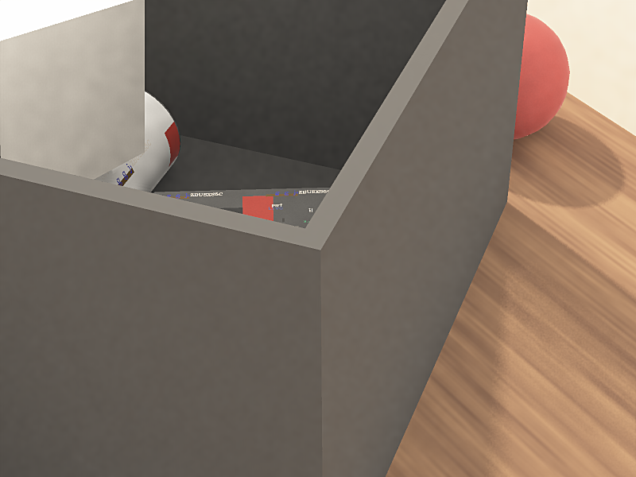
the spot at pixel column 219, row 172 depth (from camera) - 684 millimeters
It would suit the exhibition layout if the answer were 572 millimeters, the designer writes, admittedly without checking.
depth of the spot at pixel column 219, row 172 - 684 millimeters
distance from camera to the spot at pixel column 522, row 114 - 675 millimeters
